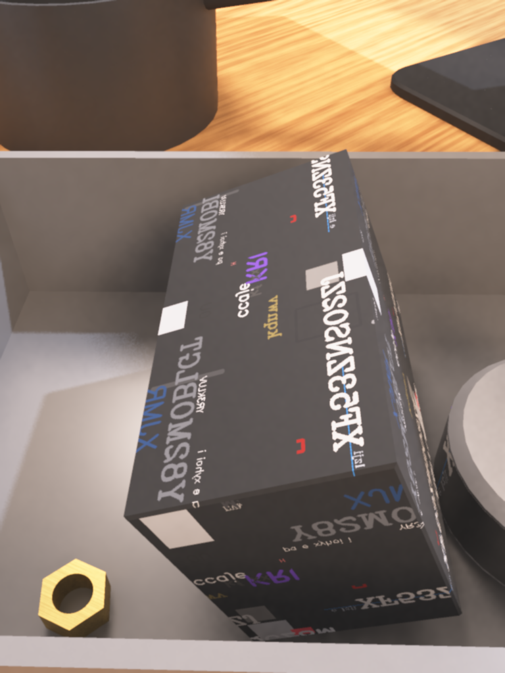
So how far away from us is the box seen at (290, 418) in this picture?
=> The distance from the camera to the box seen at (290, 418) is 145 mm.
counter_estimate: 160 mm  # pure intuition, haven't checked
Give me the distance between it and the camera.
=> The box seen at (290, 418) is at a depth of 145 mm.
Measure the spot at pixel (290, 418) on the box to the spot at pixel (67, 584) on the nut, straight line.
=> The segment joining the spot at pixel (290, 418) on the box and the spot at pixel (67, 584) on the nut has a length of 106 mm.
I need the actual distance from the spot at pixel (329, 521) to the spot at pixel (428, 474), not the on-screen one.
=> The segment joining the spot at pixel (329, 521) and the spot at pixel (428, 474) has a length of 59 mm.
